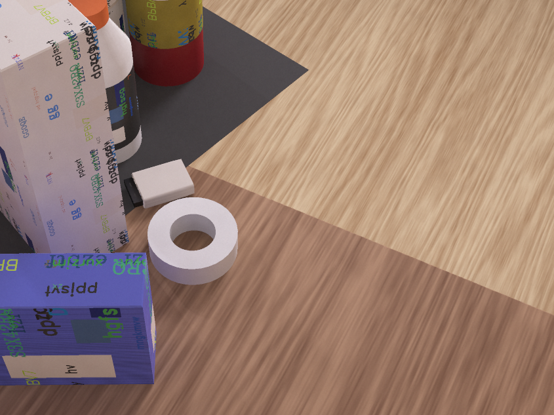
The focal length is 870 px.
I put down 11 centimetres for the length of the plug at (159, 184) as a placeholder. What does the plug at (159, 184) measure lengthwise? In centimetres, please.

The longest visible dimension of the plug at (159, 184) is 4.6 cm.

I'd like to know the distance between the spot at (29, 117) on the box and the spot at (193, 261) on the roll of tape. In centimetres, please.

The vector from the spot at (29, 117) on the box to the spot at (193, 261) on the roll of tape has a length of 16.2 cm.

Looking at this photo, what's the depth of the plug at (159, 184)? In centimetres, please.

Relative to the camera, the plug at (159, 184) sits at a depth of 63.8 cm.

